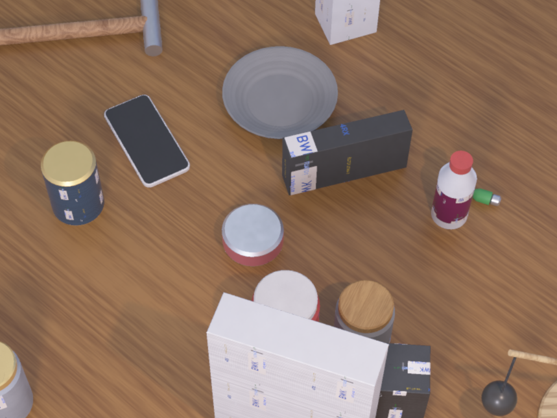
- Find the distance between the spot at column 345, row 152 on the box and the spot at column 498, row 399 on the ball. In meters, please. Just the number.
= 0.43
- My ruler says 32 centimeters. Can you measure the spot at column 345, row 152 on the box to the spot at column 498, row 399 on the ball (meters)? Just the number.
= 0.32
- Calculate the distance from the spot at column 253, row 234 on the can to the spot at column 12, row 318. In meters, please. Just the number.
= 0.26
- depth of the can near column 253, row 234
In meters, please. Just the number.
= 1.28
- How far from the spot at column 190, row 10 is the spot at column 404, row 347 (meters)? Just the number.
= 0.54
